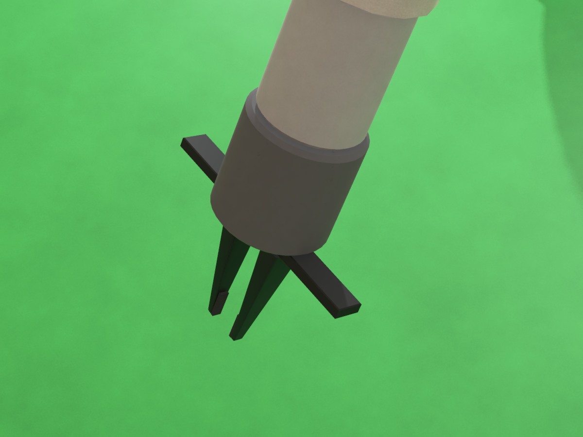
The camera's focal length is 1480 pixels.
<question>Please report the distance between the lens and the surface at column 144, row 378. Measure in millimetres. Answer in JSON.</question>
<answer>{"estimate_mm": 877}</answer>
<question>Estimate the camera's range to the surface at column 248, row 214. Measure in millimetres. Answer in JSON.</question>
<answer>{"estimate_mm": 662}</answer>
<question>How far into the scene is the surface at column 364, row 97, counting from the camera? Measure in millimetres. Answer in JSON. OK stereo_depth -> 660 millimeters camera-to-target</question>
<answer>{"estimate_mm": 660}</answer>
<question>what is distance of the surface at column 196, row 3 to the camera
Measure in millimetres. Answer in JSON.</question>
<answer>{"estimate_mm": 1099}</answer>
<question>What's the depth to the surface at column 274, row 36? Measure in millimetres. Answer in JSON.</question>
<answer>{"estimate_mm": 1083}</answer>
